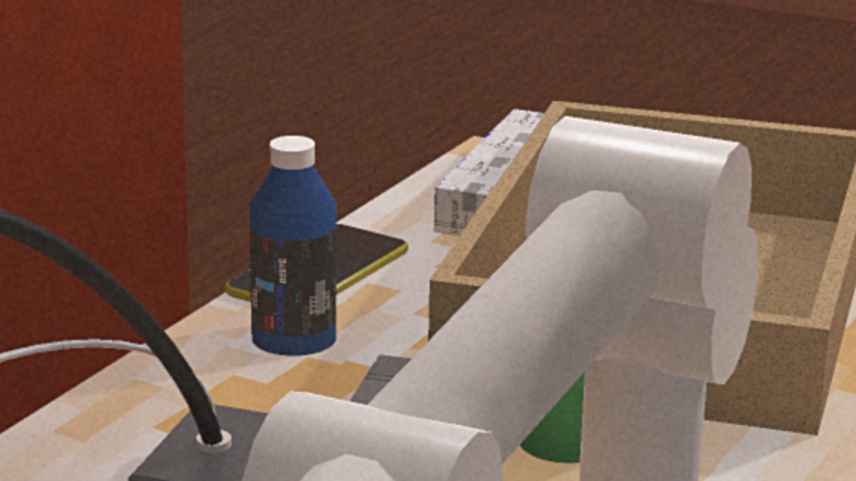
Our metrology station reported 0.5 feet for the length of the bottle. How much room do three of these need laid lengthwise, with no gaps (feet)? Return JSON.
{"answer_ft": 1.5}
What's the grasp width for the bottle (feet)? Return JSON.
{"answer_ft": 0.2}
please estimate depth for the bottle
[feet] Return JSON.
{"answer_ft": 4.9}
